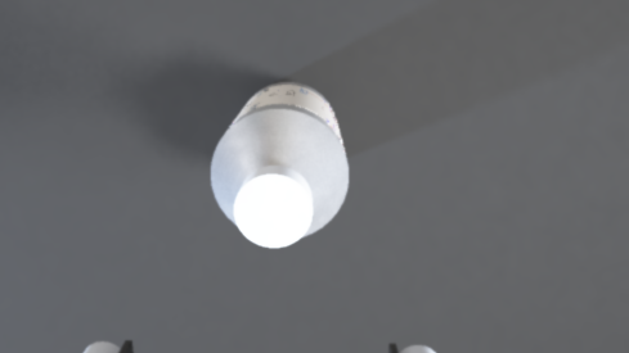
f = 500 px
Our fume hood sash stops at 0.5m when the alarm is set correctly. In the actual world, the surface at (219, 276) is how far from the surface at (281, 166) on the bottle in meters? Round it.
about 0.19m

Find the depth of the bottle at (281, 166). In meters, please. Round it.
about 0.2m

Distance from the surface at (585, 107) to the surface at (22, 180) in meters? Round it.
about 0.38m

